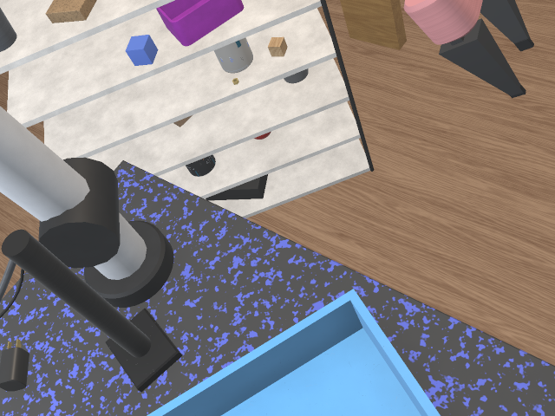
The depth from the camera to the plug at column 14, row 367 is 80 cm.
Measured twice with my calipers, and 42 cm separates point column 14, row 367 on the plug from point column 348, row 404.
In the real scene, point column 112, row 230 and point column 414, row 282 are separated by 89.9 cm, point to point.
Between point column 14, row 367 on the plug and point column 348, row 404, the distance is 42 cm.
